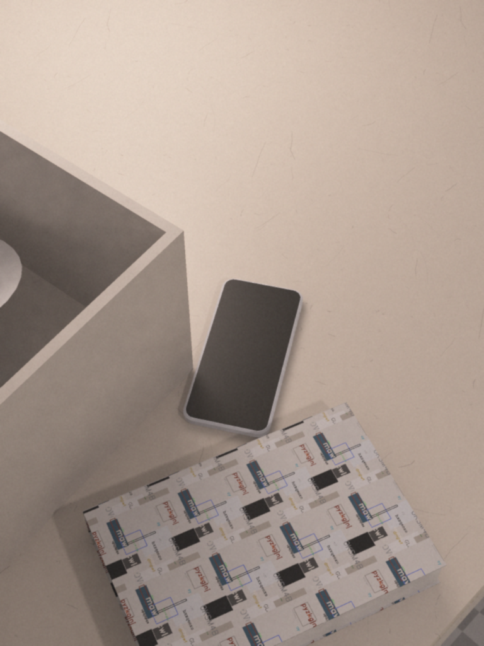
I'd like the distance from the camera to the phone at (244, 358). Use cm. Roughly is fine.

about 87 centimeters

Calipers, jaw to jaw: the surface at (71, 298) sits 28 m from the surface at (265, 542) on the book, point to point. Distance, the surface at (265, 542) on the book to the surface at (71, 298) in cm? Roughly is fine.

I think there's been a mix-up: it looks like 28 centimeters, not 28 m.

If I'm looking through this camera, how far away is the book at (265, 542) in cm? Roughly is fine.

about 75 centimeters

